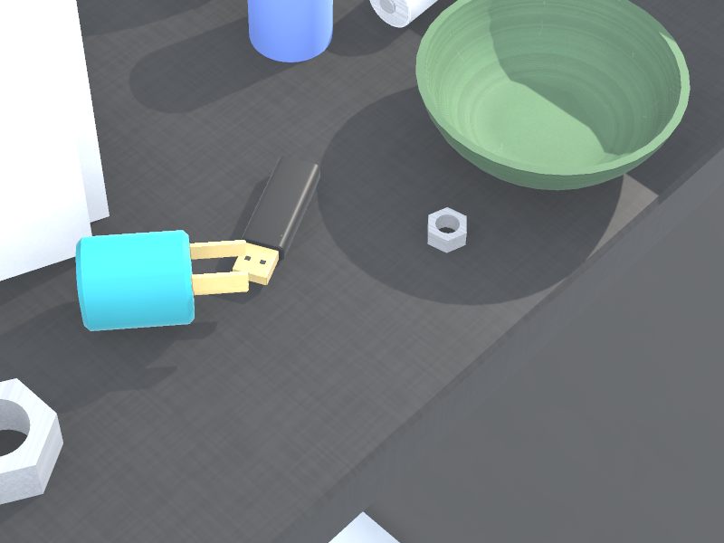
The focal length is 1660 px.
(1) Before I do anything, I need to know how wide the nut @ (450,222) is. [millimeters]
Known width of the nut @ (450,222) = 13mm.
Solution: Using the given value, 13mm.
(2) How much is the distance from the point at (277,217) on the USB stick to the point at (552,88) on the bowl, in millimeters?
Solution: I get 118mm.
